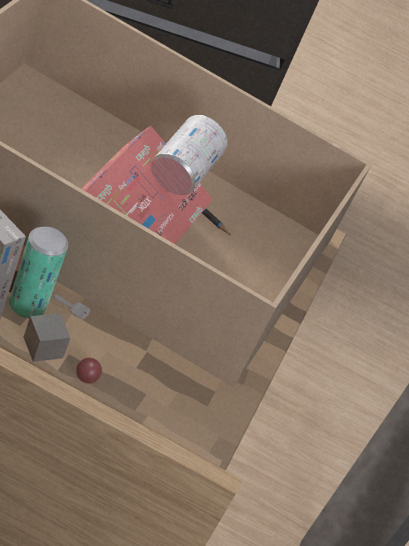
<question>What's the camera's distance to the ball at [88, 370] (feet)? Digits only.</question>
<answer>5.4</answer>
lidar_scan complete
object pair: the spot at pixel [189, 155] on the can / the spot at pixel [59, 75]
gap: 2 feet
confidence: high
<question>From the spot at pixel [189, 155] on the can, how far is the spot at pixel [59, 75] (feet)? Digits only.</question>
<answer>2</answer>
